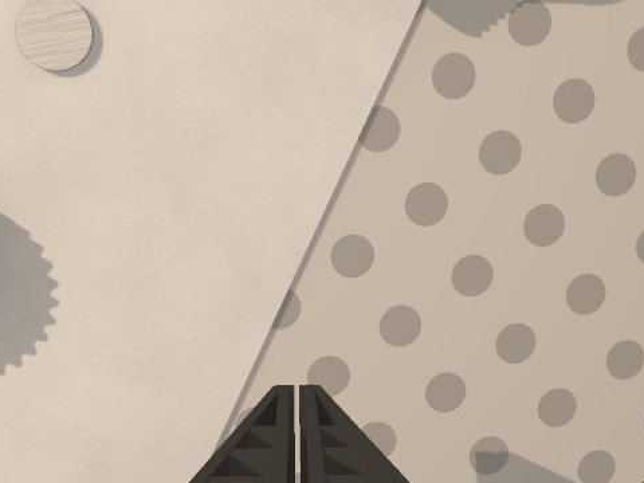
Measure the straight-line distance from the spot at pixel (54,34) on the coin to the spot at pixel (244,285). 8.2 cm
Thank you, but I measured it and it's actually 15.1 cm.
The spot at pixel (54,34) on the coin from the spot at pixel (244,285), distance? 15.1 cm
